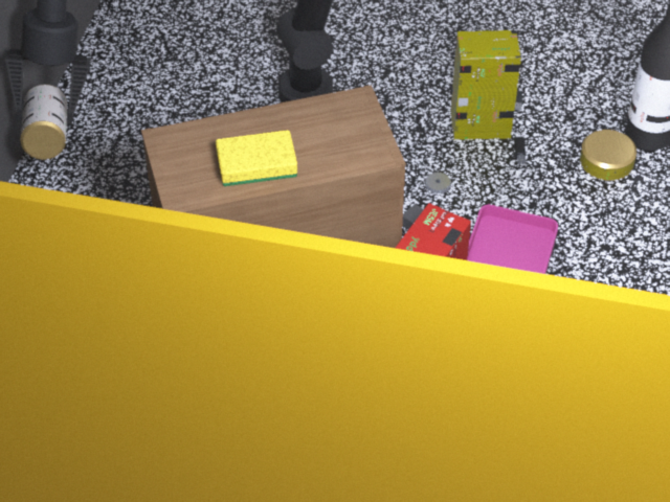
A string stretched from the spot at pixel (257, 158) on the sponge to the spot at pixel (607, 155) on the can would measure 0.65 m.
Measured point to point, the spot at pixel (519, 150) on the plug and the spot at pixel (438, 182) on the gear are 0.14 m apart.
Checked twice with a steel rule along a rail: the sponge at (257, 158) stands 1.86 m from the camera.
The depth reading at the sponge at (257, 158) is 1.86 m.
